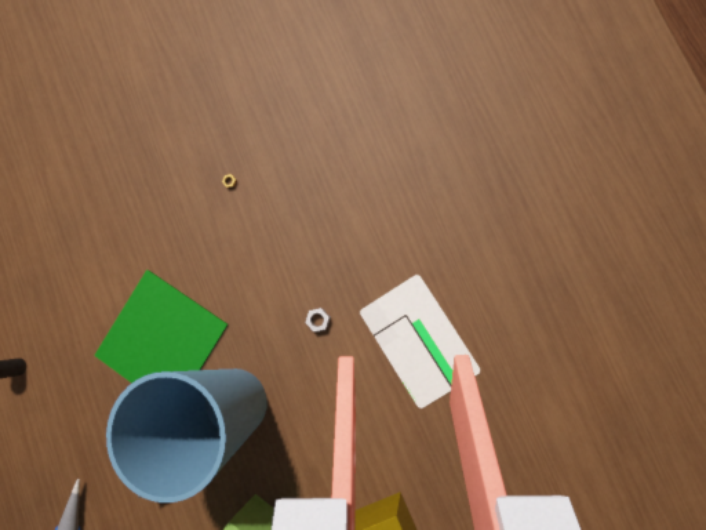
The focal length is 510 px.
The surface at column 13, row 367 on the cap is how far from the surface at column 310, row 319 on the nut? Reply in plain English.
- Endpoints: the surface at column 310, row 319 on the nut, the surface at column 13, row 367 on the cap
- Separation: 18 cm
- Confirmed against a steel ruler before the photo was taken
The answer is 18 cm.
